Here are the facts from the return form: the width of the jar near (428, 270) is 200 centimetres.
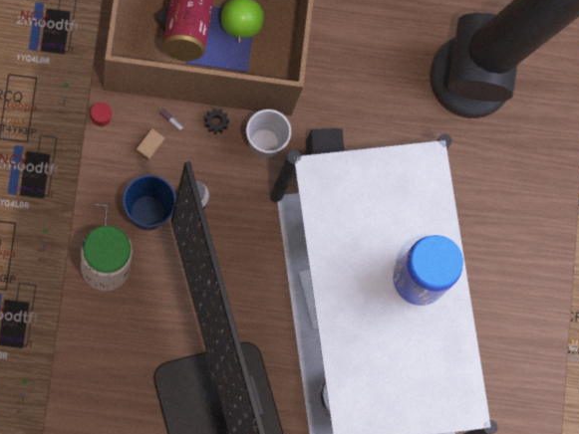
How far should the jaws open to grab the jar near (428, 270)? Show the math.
200 centimetres can't be right, so I'll go by the picture.
Distance from the camera ≈ 269.9 cm
Edges: (409, 250), (447, 289)
Size in the image = √((447 - 409)² + (289 - 250)²) = 54 px
Focal length ≈ 1990 px
True size = distance from the camera · size in the image / focal length = 269.9 · 54 / 1990 = 7.3 cm
